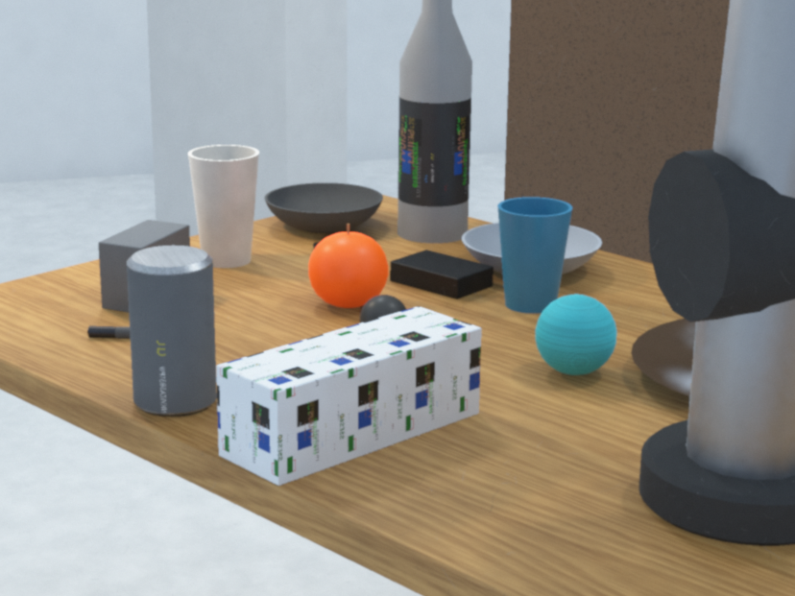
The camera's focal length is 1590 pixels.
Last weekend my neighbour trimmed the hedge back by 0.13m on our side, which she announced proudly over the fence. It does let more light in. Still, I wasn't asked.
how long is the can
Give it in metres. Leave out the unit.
0.13
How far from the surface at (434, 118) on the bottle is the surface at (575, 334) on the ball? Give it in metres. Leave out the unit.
0.43
